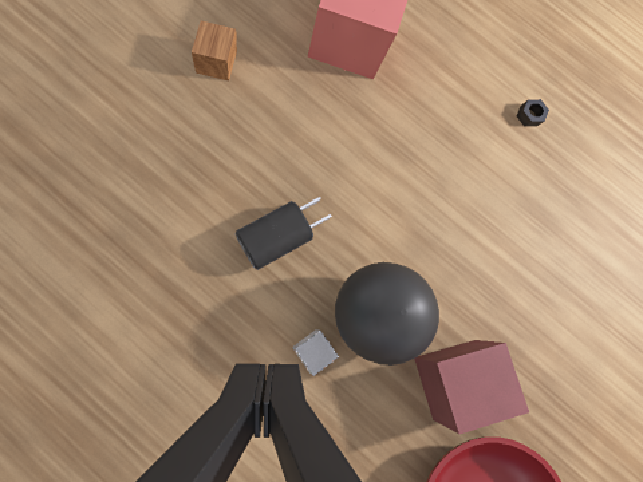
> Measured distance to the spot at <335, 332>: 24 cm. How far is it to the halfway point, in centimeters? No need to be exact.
12 cm
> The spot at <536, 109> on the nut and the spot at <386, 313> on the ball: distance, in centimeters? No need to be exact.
18 cm
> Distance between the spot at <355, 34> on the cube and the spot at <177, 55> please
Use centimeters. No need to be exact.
11 cm
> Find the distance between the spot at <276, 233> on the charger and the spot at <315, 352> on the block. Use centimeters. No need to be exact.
6 cm
